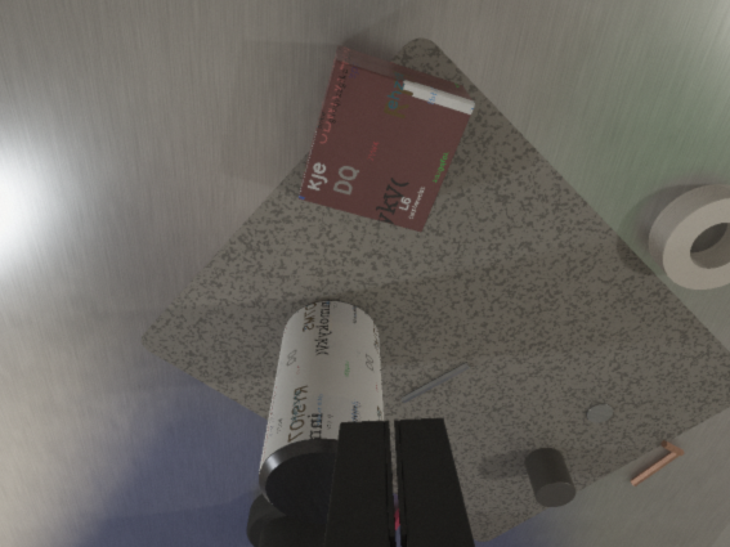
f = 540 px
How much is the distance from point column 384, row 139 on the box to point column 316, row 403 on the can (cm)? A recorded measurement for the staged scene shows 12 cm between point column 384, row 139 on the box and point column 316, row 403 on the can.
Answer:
12 cm
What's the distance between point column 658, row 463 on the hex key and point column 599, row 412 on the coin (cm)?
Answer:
7.6 cm
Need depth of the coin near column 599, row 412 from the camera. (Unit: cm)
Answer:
36.4 cm
